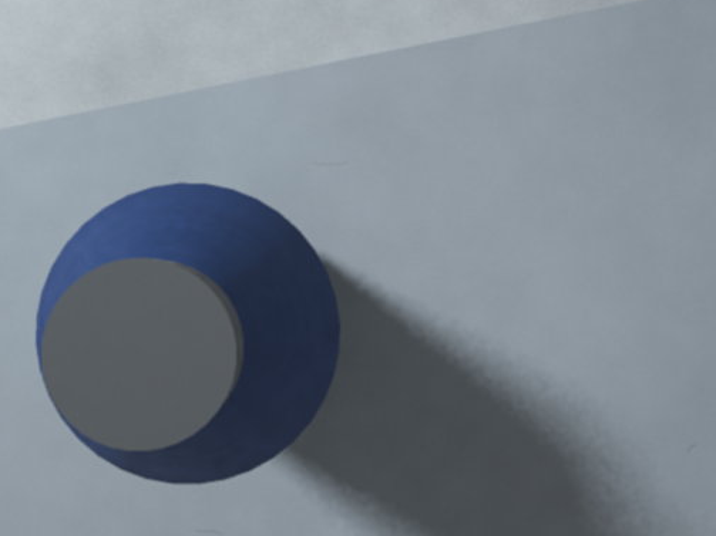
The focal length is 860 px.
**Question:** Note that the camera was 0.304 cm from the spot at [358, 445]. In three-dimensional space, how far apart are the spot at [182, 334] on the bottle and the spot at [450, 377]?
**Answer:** 0.185 m

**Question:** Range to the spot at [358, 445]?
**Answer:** 0.304 cm can't be right. It looks like about 0.304 m.

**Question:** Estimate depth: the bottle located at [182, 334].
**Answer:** 0.134 m

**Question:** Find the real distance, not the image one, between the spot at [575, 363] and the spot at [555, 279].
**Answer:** 0.031 m

